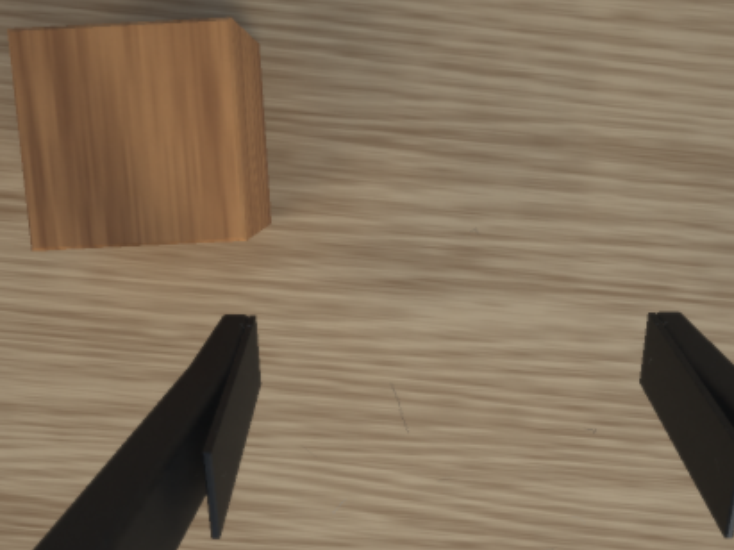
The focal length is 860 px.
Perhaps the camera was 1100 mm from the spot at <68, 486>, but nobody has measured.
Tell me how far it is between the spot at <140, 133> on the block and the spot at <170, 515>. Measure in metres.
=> 0.059
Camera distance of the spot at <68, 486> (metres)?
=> 0.173
